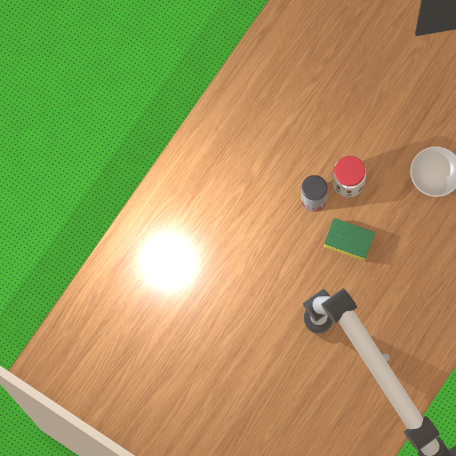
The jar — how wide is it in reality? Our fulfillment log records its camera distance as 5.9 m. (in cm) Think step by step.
Distance ≈ 590.0 cm (as stated)
Endpoints: (333, 176), (365, 176)
Size in pixels = 365 − 333 = 32 px
Focal length ≈ 2010 px
Physical size = distance × size in pixels / focal length = 590.0 × 32 / 2010 = 9.4 cm
